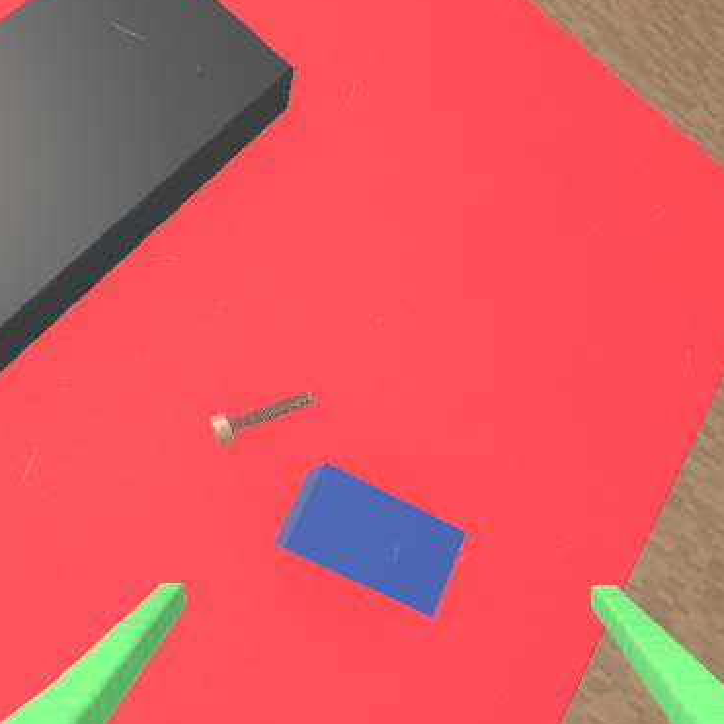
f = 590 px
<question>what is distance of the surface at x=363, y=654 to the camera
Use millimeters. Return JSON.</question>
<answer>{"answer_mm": 220}</answer>
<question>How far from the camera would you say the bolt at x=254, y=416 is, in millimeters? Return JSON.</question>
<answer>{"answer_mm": 226}</answer>
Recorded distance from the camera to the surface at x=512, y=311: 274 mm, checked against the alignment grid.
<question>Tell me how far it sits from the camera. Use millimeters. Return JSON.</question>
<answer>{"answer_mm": 274}</answer>
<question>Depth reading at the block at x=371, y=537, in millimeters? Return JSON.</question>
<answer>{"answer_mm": 194}</answer>
